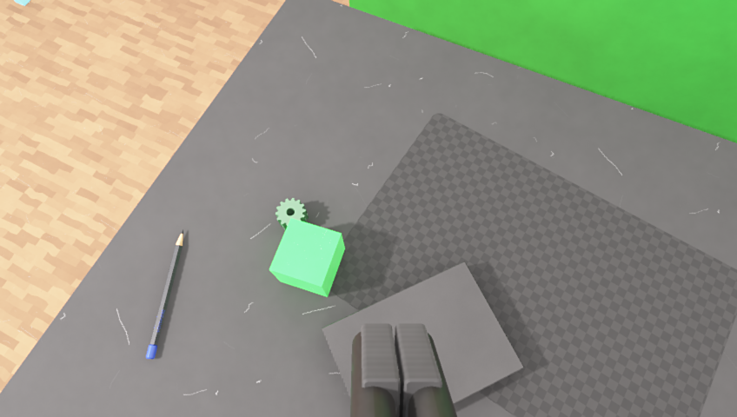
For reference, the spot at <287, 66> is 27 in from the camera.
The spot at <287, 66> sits 27 in from the camera.
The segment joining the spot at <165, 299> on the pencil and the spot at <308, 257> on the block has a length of 7.7 in.
